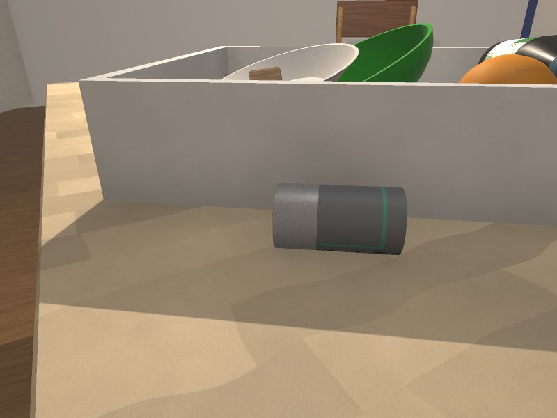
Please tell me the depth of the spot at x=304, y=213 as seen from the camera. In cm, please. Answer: 18.4
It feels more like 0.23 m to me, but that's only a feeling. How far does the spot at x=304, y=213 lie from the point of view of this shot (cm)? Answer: 18.4
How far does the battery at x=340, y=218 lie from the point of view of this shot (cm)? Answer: 18.2
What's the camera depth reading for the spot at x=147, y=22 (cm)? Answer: 355.8
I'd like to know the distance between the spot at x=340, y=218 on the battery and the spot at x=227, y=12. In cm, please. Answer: 369.2
